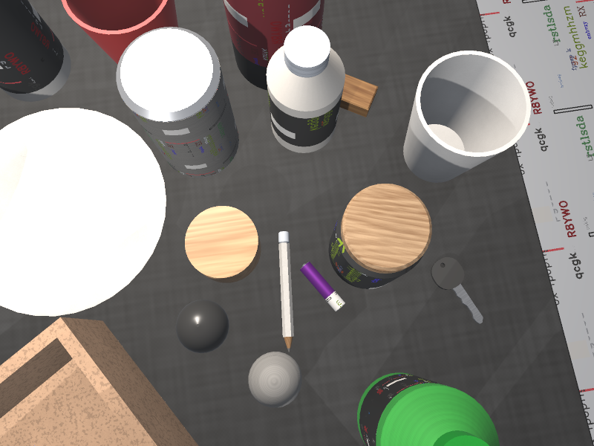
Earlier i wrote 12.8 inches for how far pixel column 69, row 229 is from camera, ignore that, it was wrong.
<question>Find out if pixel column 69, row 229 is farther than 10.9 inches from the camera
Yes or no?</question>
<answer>Yes</answer>
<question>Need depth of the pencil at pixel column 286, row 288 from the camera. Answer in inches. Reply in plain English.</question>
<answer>15.9 inches from the camera.</answer>
